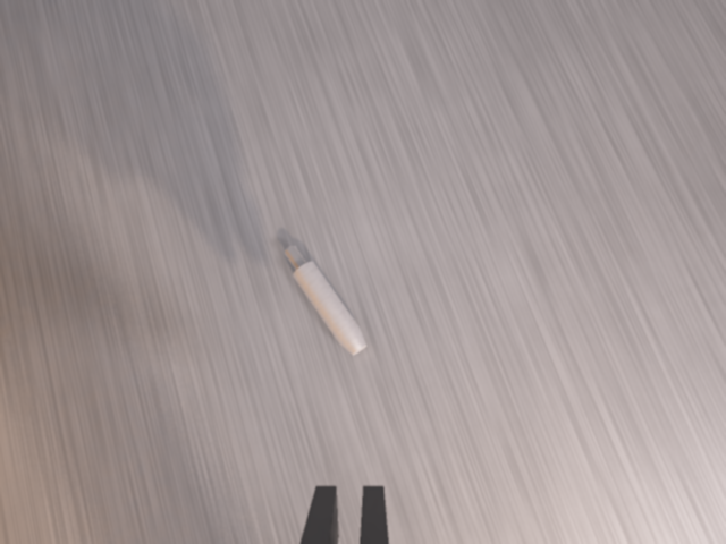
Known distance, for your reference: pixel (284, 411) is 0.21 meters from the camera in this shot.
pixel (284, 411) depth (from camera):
0.21 meters
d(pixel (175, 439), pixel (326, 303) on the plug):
0.082 meters
